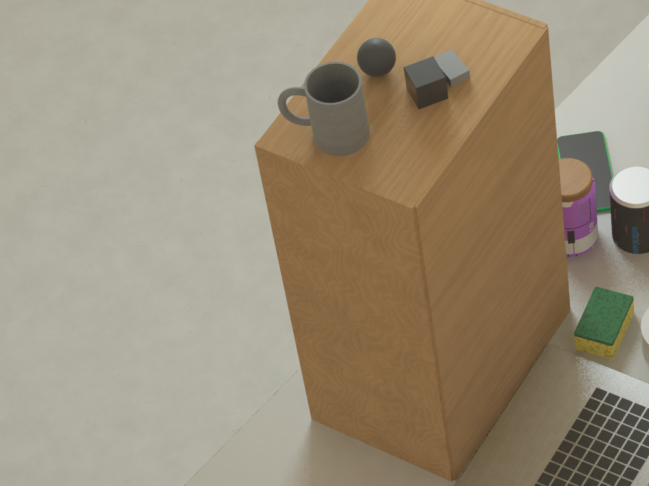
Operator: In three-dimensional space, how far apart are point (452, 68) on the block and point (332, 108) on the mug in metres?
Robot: 0.19 metres
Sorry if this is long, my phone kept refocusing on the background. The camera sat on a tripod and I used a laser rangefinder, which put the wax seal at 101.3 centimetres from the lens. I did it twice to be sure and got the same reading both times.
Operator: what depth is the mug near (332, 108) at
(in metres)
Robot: 3.23 metres
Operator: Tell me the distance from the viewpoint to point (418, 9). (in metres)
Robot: 3.43 metres
